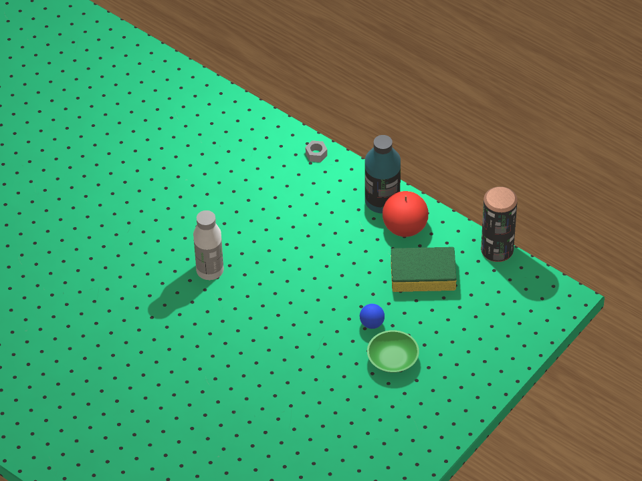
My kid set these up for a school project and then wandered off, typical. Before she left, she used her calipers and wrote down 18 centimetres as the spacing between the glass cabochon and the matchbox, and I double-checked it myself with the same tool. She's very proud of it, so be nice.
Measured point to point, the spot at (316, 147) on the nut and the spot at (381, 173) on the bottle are 20 centimetres apart.
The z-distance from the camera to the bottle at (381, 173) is 399 centimetres.
